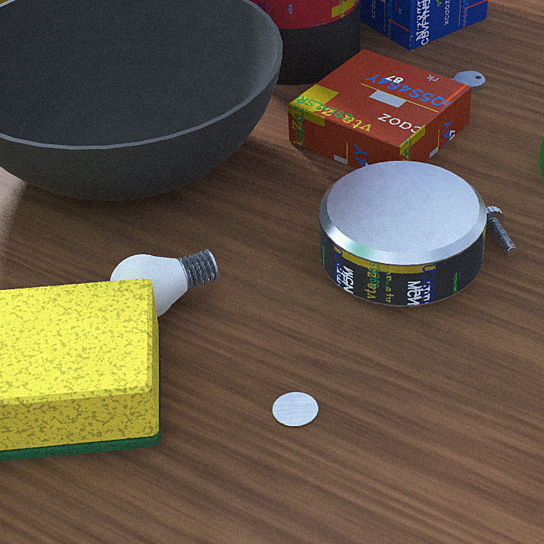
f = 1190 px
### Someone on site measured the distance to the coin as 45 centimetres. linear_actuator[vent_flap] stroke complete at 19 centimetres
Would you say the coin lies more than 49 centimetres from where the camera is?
nope

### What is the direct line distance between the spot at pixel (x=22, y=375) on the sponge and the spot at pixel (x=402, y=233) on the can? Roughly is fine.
16 centimetres

